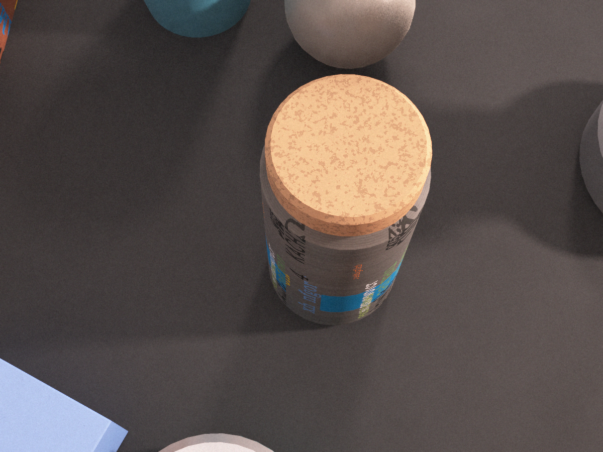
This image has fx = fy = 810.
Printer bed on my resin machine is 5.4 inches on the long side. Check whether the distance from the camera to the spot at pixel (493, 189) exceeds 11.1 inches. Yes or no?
Yes.
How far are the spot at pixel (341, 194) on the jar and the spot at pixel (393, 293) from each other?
5.4 inches.
